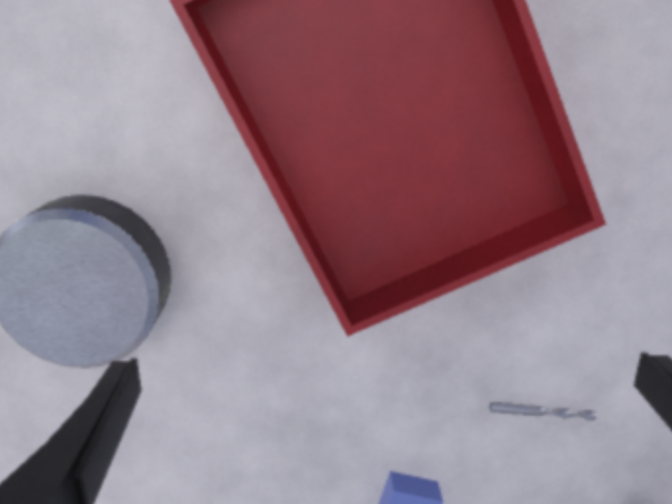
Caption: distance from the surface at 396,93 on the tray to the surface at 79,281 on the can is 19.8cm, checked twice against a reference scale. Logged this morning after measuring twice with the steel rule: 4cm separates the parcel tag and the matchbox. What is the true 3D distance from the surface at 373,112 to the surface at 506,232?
I get 10.3cm.
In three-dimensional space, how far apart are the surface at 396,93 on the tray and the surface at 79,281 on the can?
It's 19.8cm.
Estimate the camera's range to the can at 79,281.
Depth: 31.2cm.
